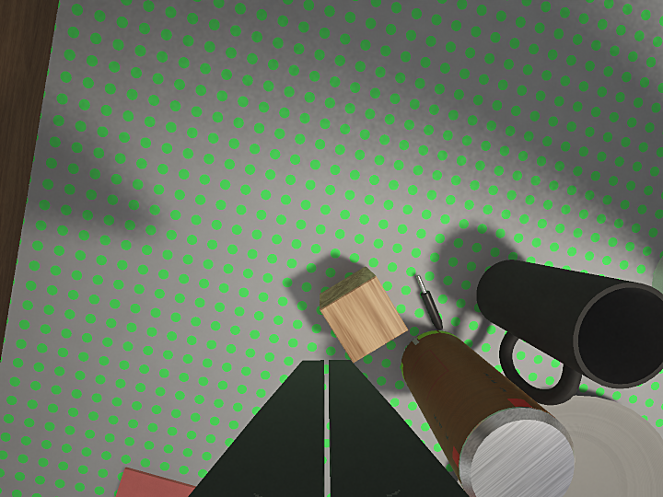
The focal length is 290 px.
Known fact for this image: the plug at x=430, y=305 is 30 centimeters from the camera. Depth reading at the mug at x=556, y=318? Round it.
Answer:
~21 centimeters
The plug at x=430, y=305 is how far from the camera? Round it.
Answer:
30 centimeters
